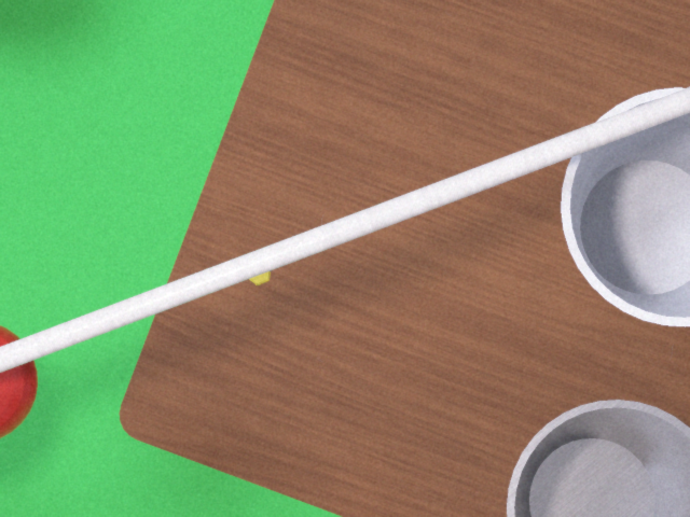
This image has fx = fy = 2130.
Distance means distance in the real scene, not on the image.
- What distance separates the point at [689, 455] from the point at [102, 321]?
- They're about 10.3 inches apart.
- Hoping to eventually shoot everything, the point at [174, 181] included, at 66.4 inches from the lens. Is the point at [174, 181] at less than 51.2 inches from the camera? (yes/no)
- yes
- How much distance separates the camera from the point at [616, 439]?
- It's 34.8 inches away.
